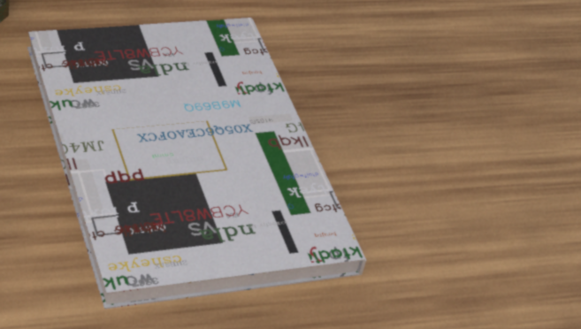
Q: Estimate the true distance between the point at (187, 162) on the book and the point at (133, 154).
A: ~31 millimetres
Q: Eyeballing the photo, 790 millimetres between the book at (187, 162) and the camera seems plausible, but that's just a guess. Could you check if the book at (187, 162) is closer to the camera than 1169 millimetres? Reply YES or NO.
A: YES
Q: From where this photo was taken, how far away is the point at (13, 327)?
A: ~702 millimetres
